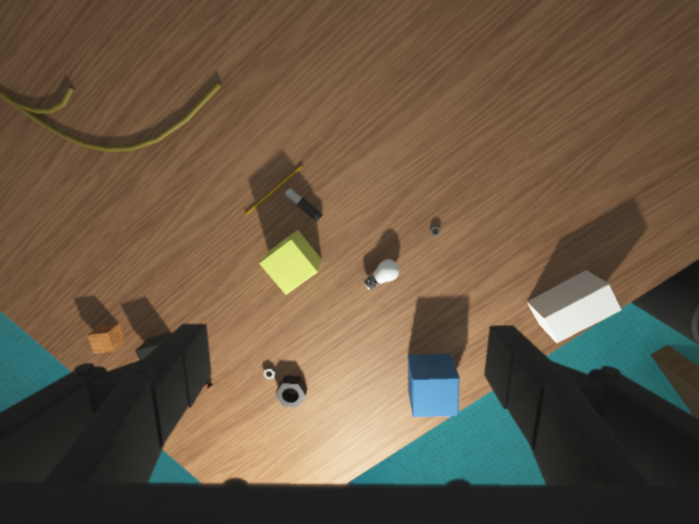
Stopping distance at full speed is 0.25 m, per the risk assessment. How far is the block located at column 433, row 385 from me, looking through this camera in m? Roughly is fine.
0.43 m
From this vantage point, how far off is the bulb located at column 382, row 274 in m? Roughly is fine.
0.42 m
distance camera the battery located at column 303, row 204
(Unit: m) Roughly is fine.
0.41 m
